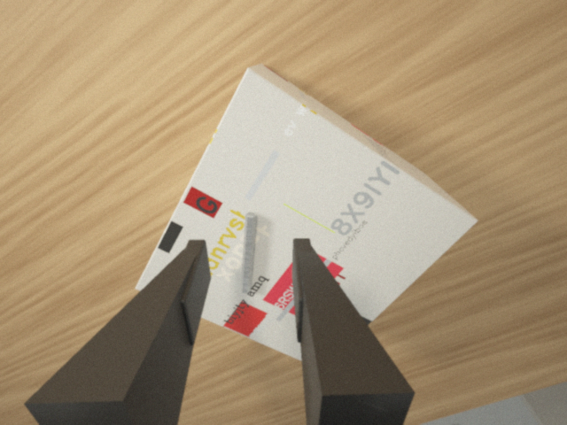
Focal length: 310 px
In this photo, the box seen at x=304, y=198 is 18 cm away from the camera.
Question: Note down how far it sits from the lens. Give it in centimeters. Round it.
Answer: 18

